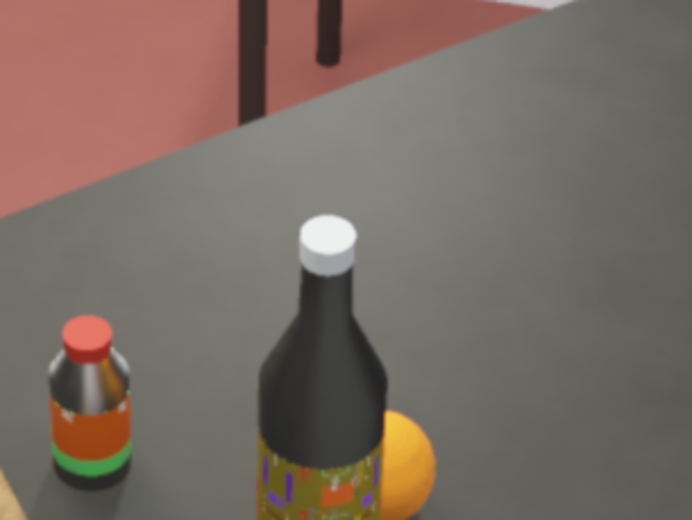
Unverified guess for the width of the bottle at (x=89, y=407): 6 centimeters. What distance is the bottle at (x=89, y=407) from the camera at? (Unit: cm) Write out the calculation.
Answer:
True size ≈ 4.8 cm
Edges: (50, 404), (127, 401)
Size in pixels = √((127 - 50)² + (404 - 401)²) = 77 px
Focal length ≈ 3250 px
Distance = focal length · true size / size in pixels = 3250 · 4.8 / 77 = 202.6 cm
